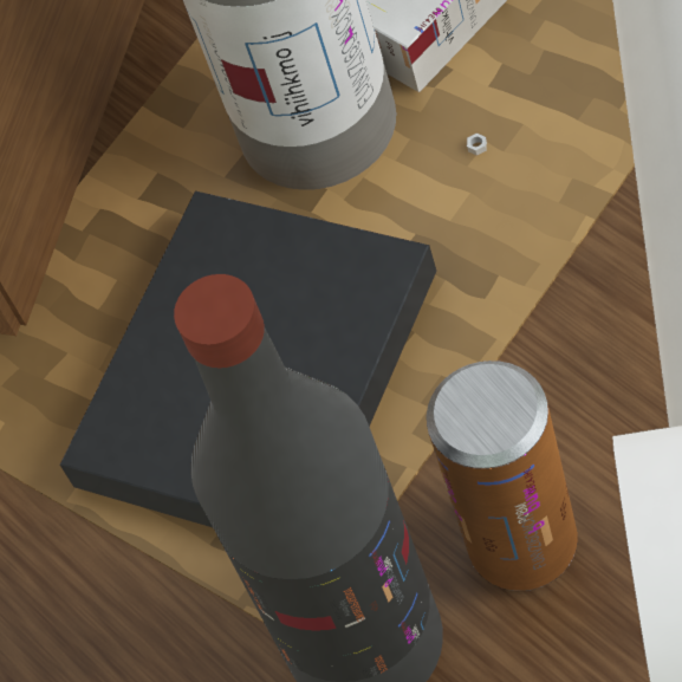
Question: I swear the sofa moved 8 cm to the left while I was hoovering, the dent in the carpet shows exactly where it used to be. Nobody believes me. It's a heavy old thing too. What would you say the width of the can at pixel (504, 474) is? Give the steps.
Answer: Depth ≈ 99.3 cm
Edge pixels: (447, 490), (561, 461)
Span in the image = √((561 - 447)² + (490 - 461)²) = 118 px
Focal length ≈ 2250 px
True span = depth · span in the image / focal length = 99.3 · 118 / 2250 = 5.2 cm
